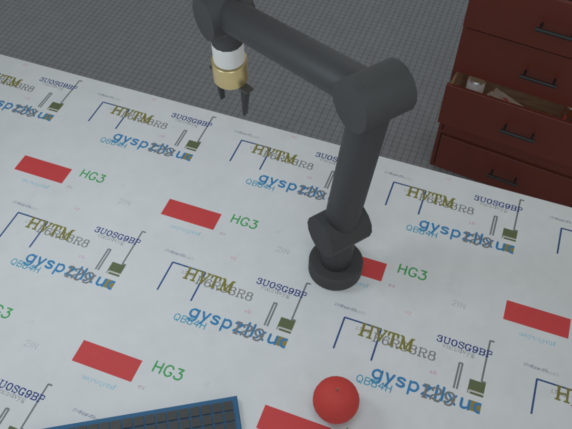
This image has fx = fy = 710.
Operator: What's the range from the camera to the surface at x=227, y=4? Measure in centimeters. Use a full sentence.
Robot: The surface at x=227, y=4 is at a depth of 123.7 cm.
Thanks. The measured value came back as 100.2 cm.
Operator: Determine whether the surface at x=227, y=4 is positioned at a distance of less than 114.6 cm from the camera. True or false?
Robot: True
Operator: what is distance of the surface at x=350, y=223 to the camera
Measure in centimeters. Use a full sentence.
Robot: Seen from the camera, the surface at x=350, y=223 lies at a depth of 99.8 cm.
